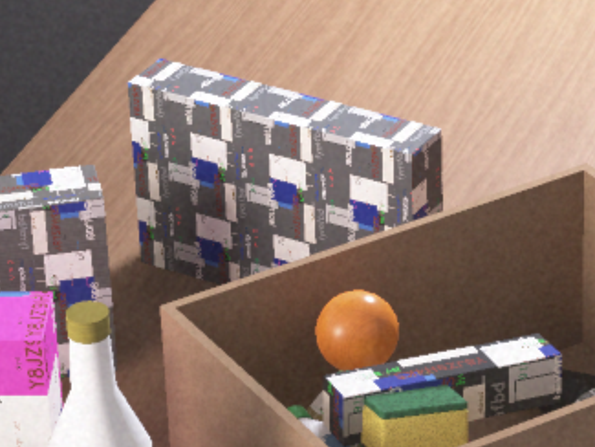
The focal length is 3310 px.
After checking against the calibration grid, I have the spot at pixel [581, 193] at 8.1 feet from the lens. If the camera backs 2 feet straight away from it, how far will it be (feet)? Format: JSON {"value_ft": 10.1}
